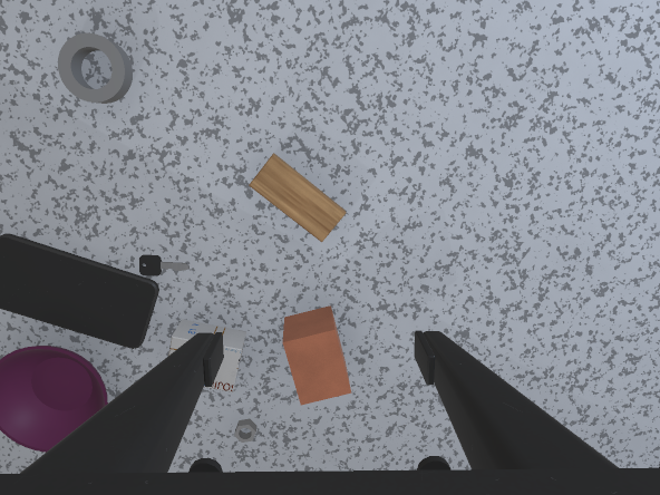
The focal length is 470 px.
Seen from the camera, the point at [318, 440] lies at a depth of 493mm.
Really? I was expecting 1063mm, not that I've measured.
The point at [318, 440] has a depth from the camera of 493mm.
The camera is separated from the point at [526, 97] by 420mm.
